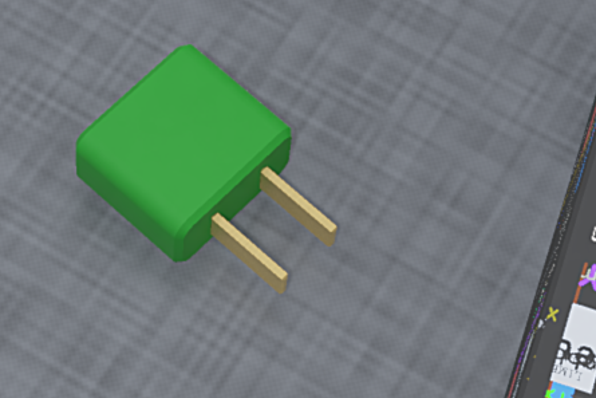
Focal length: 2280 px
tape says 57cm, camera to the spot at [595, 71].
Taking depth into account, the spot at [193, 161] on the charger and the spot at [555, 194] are 9cm apart.
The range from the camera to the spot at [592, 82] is 56.9cm.
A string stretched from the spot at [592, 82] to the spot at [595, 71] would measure 0.3cm.
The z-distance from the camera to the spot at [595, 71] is 57cm.
